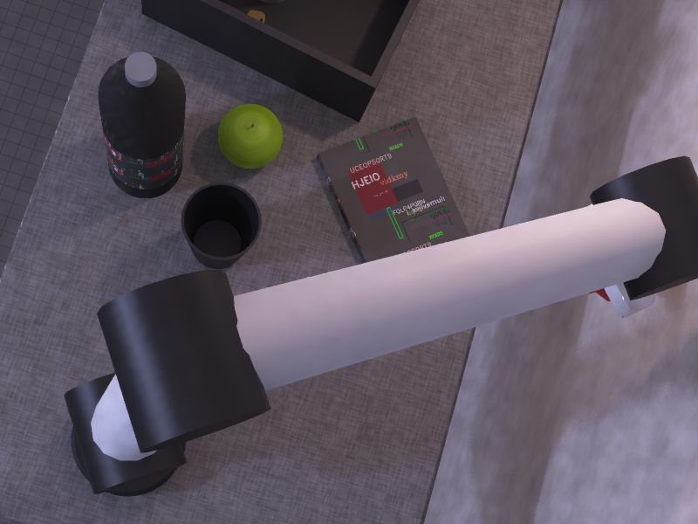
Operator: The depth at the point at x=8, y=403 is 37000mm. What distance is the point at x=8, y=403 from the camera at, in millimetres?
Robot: I think there's been a mix-up: it looks like 1353mm, not 37000mm.
